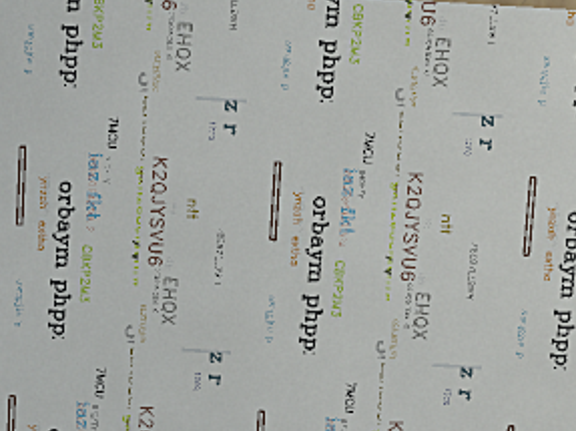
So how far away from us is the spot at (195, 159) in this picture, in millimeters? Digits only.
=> 220
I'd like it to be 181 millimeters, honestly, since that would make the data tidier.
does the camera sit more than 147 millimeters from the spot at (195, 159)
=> Yes.
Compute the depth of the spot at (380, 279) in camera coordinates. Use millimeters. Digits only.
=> 226
